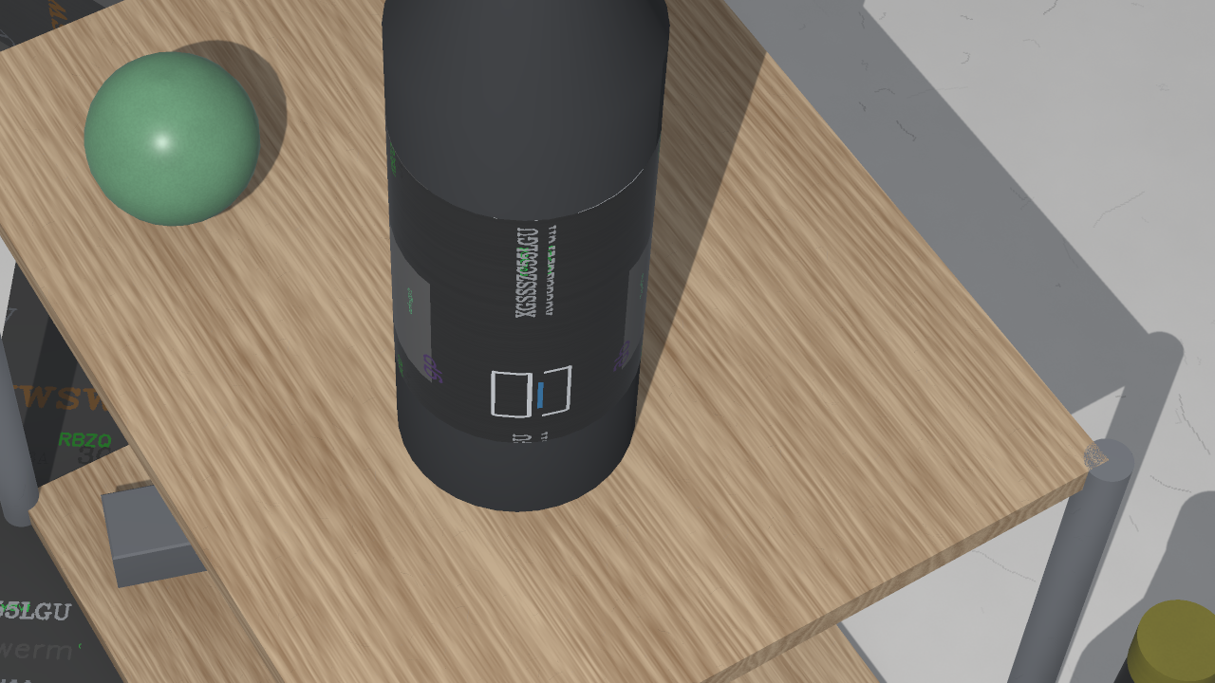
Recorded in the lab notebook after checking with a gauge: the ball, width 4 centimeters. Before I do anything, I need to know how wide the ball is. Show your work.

True size ≈ 4.0 cm, as given
Answer: 4.0 cm
